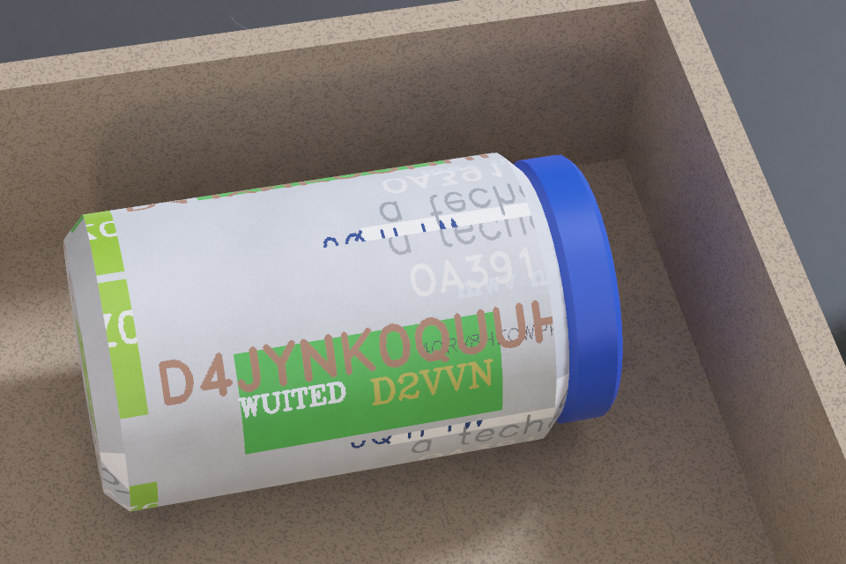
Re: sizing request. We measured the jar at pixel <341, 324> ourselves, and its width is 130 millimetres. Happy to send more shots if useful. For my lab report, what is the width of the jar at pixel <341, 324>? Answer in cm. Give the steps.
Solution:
Actual span = 13.0 cm (your figure)
There's nothing to calculate: the width is 13.0 cm.
